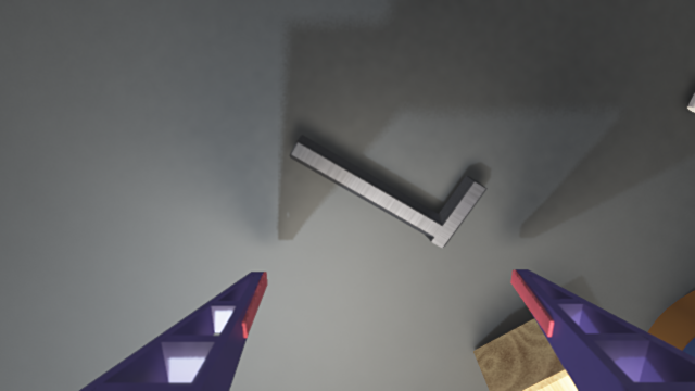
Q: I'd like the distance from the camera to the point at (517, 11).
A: 4.8 inches
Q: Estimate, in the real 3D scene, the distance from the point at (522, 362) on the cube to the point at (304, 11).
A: 5.4 inches
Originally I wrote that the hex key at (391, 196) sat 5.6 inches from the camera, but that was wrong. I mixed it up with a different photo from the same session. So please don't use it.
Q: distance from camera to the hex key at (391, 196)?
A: 5.3 inches
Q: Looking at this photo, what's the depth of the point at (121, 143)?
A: 5.4 inches
